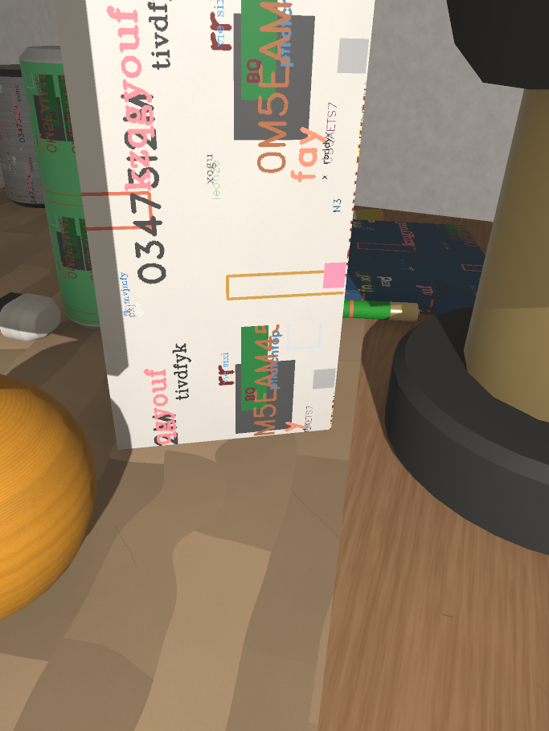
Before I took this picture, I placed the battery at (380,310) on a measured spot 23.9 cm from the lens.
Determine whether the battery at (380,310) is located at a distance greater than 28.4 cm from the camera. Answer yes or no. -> No
